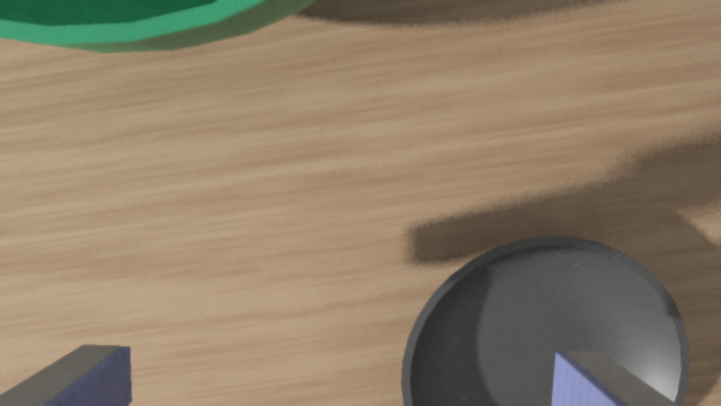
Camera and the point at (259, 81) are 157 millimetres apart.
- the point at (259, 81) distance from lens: 157 millimetres
